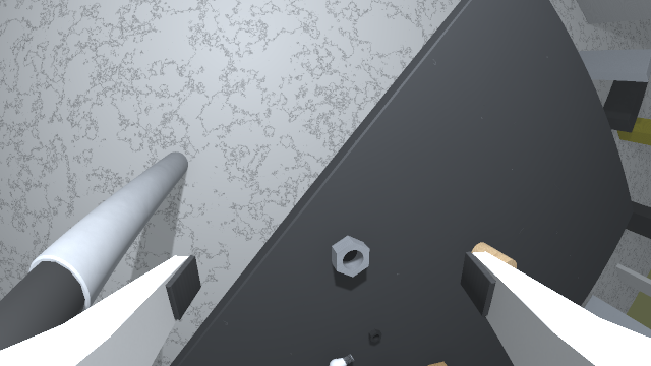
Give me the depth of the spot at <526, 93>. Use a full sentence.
In camera coordinates, the spot at <526, 93> has a depth of 395mm.
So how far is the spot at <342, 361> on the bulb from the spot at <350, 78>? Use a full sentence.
The spot at <342, 361> on the bulb and the spot at <350, 78> are 980mm apart.
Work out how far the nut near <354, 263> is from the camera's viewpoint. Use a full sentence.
The distance from the camera to the nut near <354, 263> is 369mm.
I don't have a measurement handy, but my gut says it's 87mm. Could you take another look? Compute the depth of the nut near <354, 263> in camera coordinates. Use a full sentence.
The distance between the lens and the nut near <354, 263> is 369mm.
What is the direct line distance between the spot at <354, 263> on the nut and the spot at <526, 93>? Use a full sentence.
Going straight from the spot at <354, 263> on the nut to the spot at <526, 93> covers 341mm.
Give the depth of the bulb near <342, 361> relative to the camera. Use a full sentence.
The camera is separated from the bulb near <342, 361> by 398mm.
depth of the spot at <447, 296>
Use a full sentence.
The distance between the lens and the spot at <447, 296> is 437mm.
